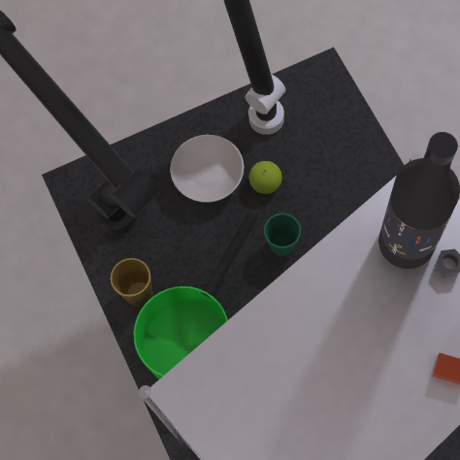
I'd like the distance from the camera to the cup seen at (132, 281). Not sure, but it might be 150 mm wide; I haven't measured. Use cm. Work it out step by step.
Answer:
Physical size ≈ 9.0 cm
Edge pixels: (117, 263), (151, 297)
Size in the image = √((151 − 117)² + (297 − 263)²) = 48 px
Focal length ≈ 920 px
Depth = focal length × physical size / size in the image = 920 × 9.0 / 48 = 172.5 cm
